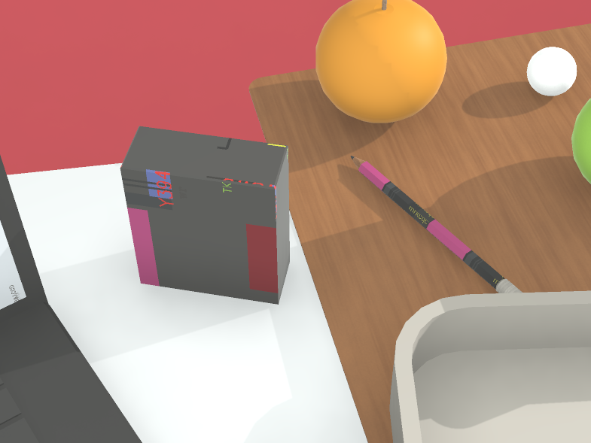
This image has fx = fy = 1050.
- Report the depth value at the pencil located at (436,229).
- approximately 54.3 cm
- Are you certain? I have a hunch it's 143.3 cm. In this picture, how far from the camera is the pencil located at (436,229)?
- approximately 54.3 cm
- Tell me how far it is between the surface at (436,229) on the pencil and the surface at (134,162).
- approximately 16.4 cm
